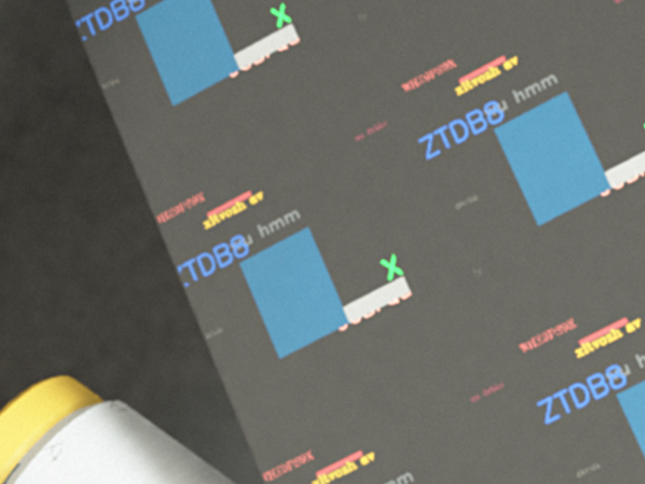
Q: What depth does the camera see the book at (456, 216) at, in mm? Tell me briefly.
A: I'd estimate 704 mm.
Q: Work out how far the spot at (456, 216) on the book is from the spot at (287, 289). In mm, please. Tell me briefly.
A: Around 53 mm.
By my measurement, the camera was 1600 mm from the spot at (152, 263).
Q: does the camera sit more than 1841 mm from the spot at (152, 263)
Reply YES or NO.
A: NO.
